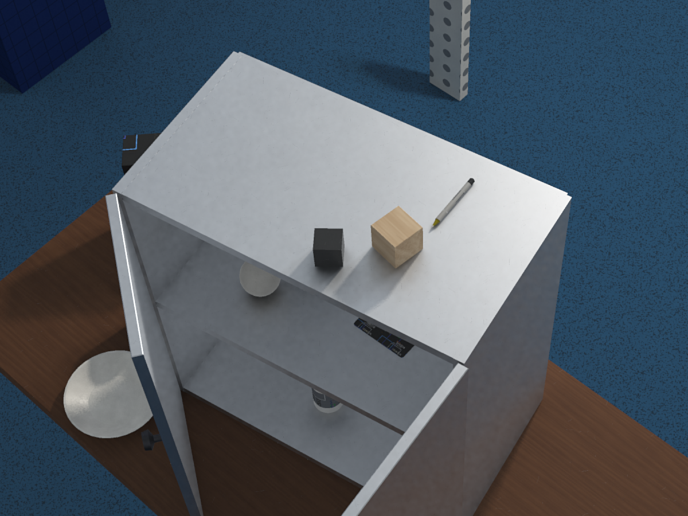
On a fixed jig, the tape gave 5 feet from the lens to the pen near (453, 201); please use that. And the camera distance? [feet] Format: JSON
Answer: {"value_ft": 5}
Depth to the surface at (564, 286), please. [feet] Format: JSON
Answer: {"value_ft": 10}
